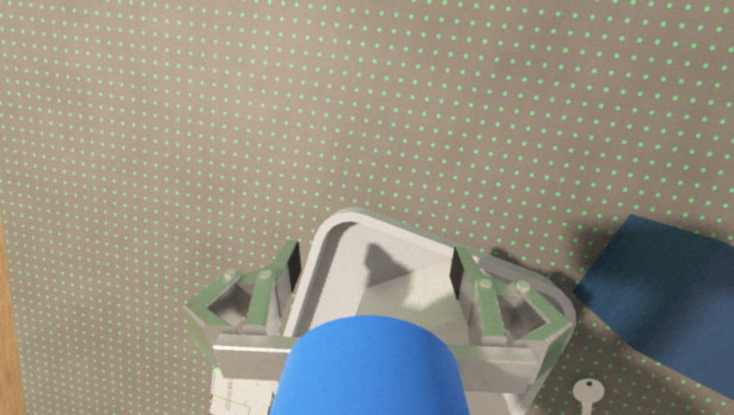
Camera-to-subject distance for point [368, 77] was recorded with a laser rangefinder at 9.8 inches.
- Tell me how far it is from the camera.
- Using the given value, 9.8 inches.
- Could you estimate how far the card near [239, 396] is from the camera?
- Depth: 13.2 inches.
